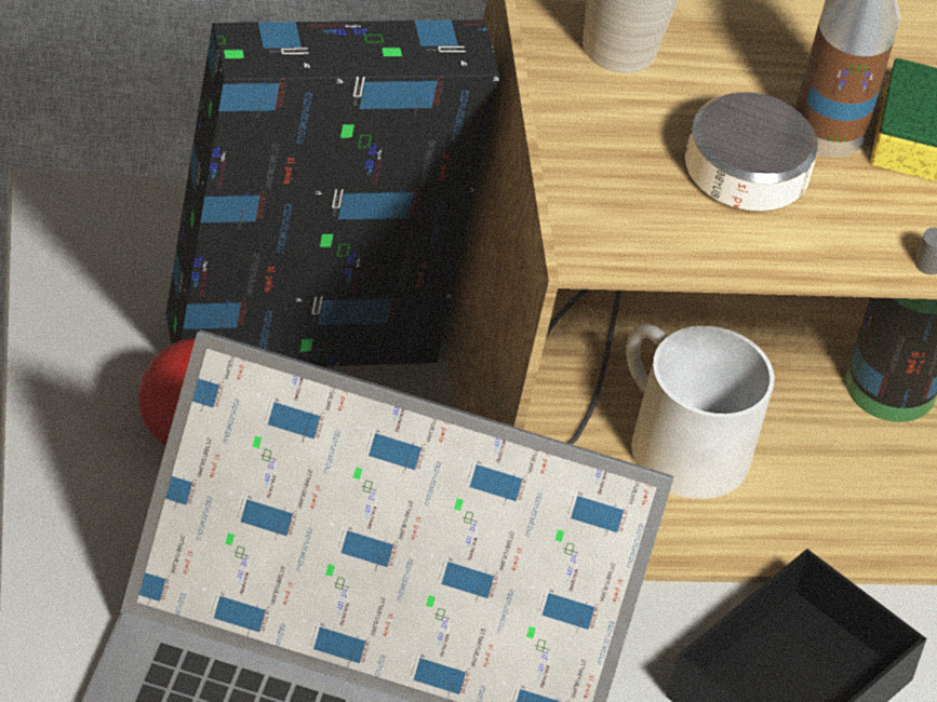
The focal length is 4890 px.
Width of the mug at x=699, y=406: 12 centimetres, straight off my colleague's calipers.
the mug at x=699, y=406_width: 12 centimetres
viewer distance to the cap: 434 centimetres
